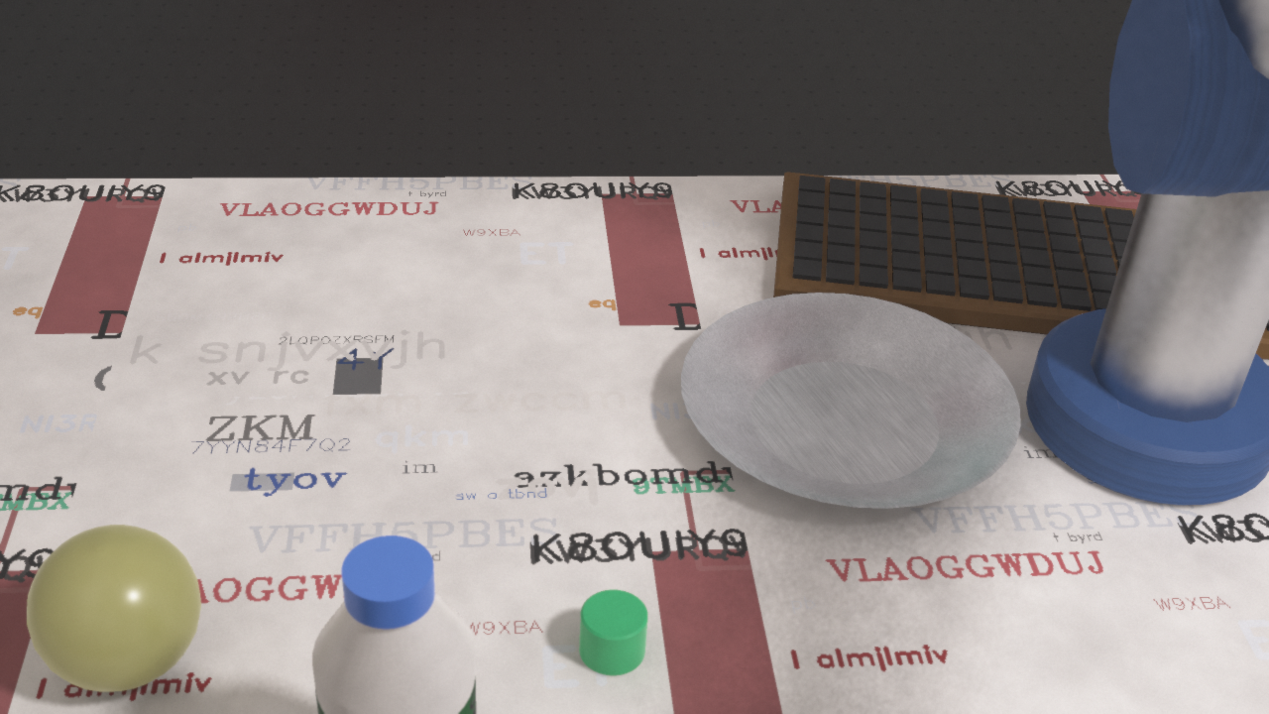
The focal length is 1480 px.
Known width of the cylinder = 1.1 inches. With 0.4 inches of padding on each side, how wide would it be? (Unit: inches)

That would be 1.9 inches.

